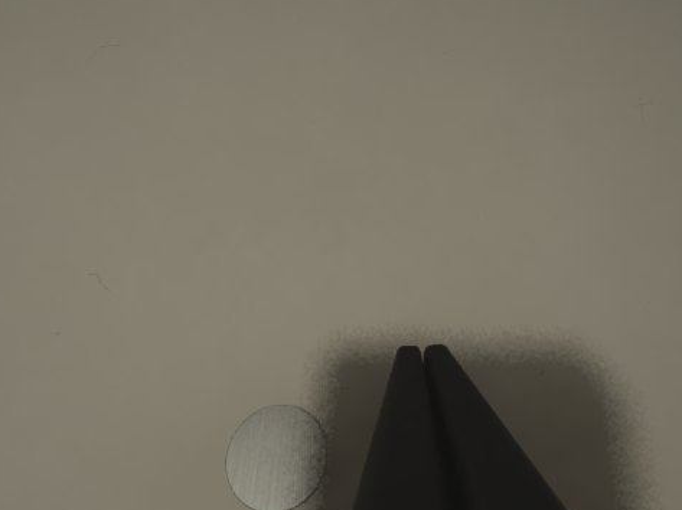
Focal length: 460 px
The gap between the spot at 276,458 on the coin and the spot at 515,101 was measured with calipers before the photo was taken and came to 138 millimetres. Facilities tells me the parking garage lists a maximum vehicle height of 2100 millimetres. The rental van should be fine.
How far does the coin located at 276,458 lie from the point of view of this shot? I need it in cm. 9.1 cm
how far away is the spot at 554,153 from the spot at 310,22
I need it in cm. 10.8 cm
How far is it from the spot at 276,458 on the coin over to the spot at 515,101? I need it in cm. 13.8 cm
